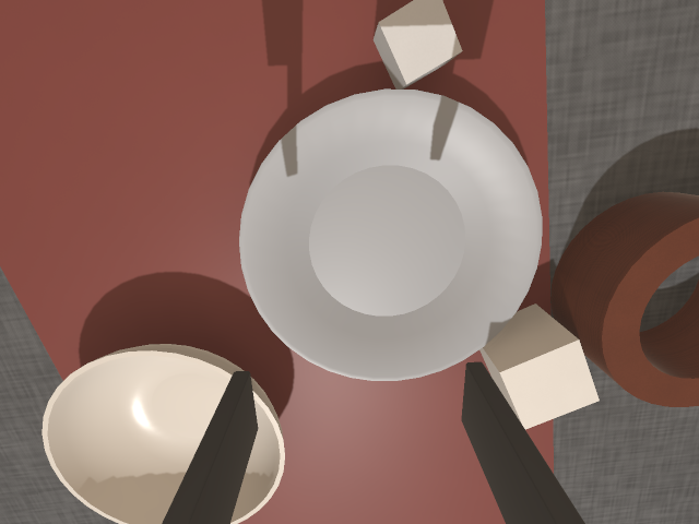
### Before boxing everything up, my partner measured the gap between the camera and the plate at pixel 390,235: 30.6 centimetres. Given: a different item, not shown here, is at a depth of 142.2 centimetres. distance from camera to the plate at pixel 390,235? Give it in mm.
306mm

